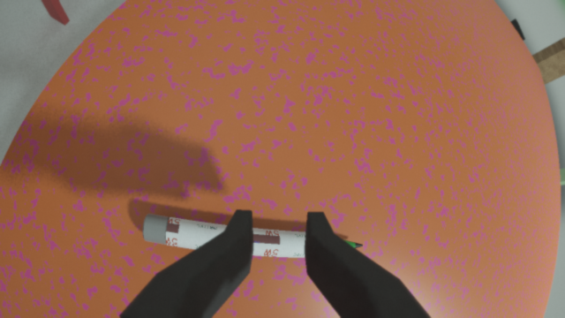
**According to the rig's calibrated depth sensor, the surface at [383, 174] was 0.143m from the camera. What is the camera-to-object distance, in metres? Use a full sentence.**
Seen from the camera, the surface at [383, 174] lies at a depth of 0.143m.

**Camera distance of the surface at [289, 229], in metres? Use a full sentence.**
Along the camera's viewing axis, the surface at [289, 229] is 0.119m out.

